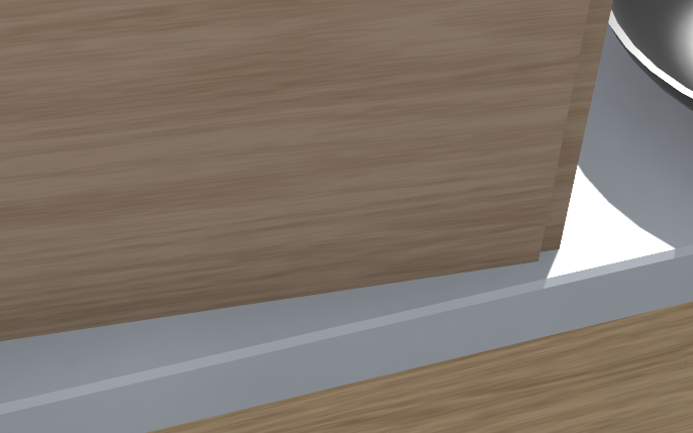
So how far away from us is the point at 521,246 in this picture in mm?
350mm.
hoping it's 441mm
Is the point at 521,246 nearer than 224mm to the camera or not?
No.
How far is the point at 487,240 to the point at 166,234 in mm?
95mm.
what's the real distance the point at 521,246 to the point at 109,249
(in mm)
121mm.
